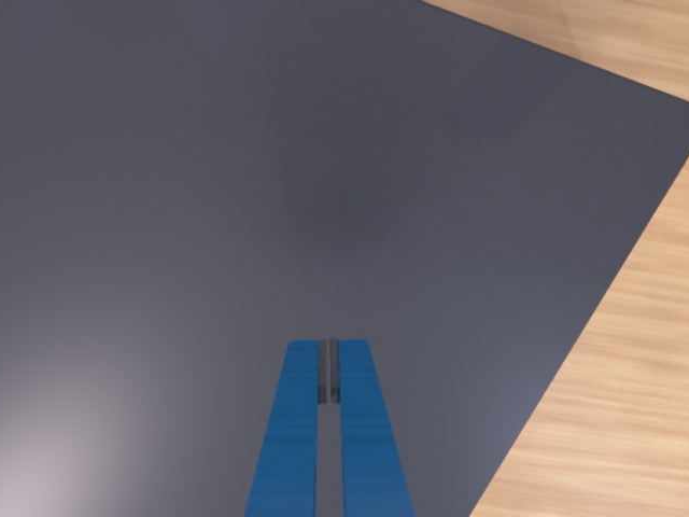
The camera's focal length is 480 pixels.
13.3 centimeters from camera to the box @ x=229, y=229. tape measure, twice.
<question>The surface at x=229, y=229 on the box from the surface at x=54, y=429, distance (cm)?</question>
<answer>9.8 centimeters</answer>
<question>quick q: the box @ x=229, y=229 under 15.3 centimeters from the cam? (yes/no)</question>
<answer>yes</answer>
